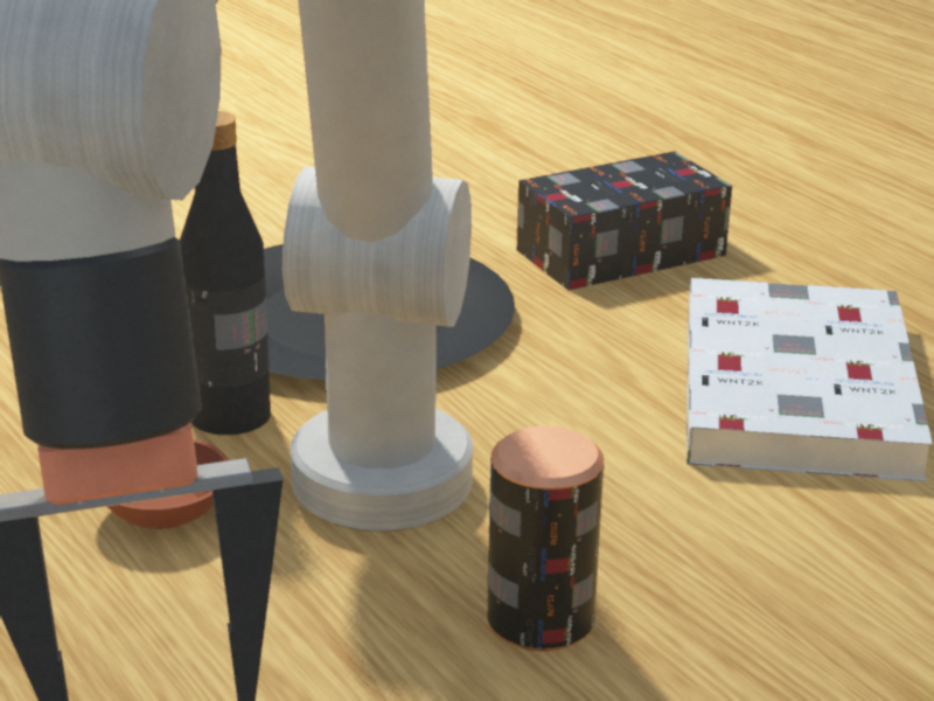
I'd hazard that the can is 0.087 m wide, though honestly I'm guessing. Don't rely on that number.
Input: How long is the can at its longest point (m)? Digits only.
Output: 0.133
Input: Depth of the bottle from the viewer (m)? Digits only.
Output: 1.205
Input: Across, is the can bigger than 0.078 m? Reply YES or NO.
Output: NO
